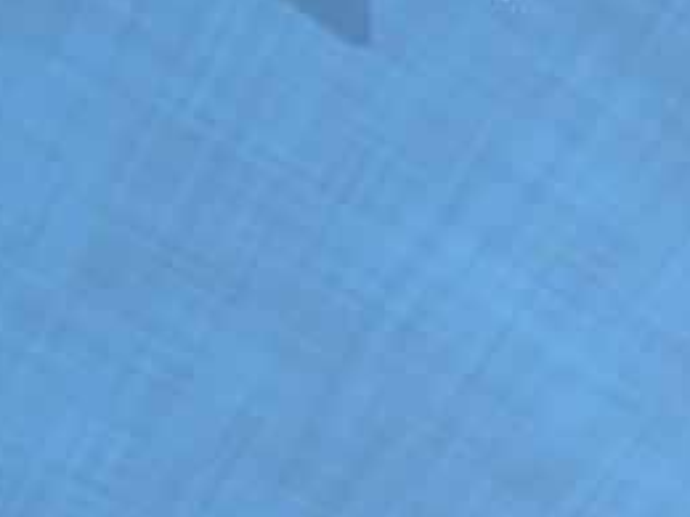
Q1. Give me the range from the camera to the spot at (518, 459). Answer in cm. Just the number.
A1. 19.9

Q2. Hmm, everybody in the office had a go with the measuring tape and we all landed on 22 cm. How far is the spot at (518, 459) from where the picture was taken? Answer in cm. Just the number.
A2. 22

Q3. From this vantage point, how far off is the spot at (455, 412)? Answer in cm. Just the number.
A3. 21.7

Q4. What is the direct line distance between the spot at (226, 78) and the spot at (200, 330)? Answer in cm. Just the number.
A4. 4.7

